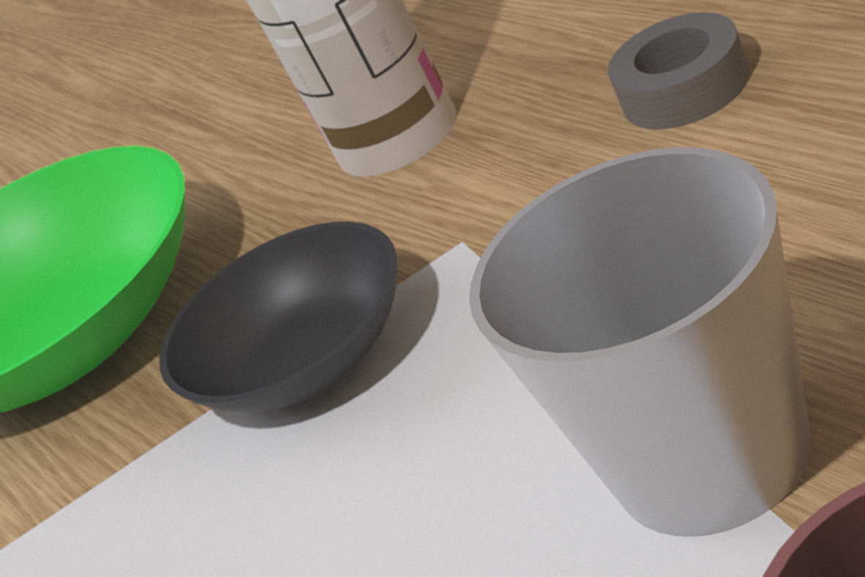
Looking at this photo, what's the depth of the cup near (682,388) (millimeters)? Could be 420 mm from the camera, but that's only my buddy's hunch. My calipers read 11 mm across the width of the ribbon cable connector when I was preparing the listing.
~363 mm
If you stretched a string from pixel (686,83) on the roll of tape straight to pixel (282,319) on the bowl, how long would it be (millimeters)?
~183 mm
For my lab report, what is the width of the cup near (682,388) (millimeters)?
~76 mm
